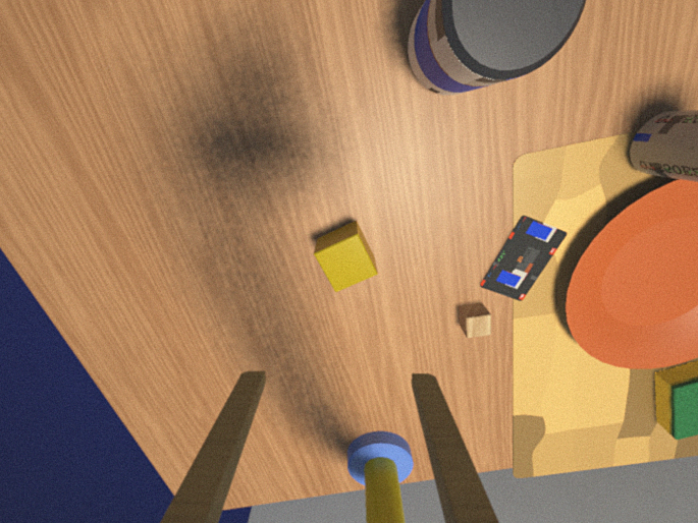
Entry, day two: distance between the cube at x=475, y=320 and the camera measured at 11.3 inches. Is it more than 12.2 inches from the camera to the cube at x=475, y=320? no
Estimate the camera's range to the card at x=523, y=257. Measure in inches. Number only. 11.2
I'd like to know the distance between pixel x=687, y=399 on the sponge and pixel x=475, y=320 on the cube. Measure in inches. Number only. 9.7
